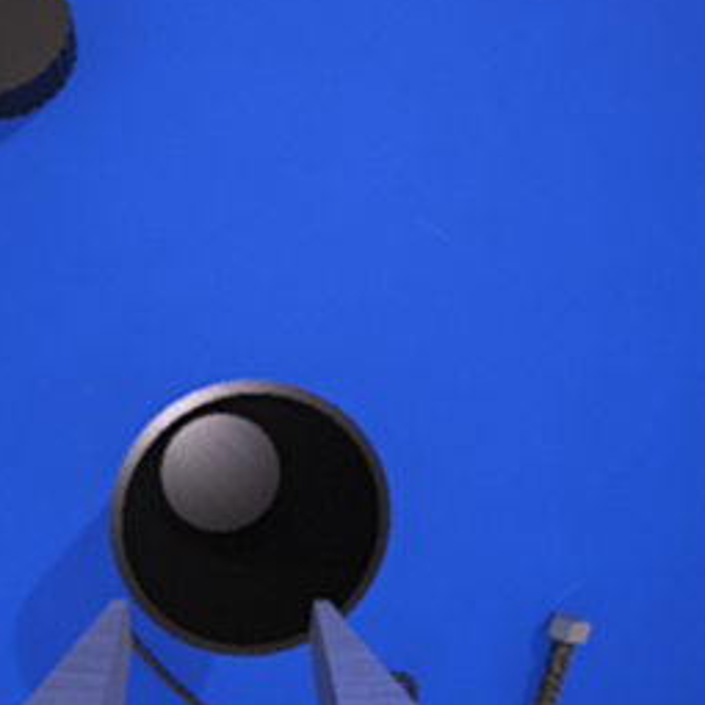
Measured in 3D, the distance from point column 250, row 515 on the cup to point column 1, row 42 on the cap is 203 mm.
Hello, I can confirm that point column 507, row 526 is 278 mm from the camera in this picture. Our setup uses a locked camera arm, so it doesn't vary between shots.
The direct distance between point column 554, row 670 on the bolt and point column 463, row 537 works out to 82 mm.
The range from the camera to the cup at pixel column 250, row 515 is 241 mm.
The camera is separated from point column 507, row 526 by 278 mm.
